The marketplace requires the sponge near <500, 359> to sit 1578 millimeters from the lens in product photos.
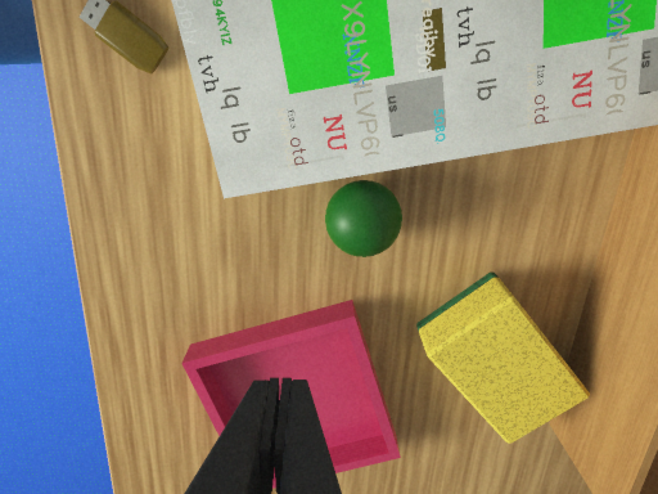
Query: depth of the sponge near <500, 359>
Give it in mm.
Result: 261 millimeters
